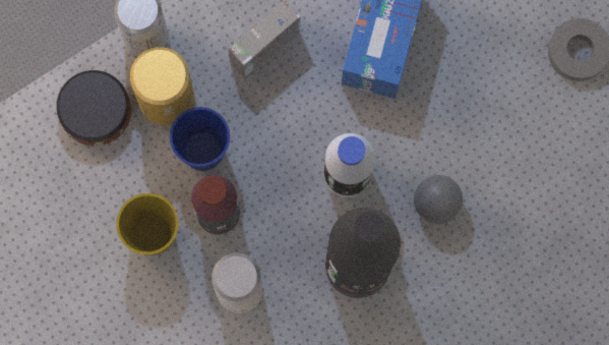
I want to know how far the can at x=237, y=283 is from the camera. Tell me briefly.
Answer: Maybe 1.96 metres.
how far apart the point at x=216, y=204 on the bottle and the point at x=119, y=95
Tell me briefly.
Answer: roughly 0.22 metres
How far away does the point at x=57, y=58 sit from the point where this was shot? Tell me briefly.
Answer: Estimated at 3.06 metres.
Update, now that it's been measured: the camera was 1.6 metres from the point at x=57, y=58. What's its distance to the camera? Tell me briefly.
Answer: That's 1.6 metres.
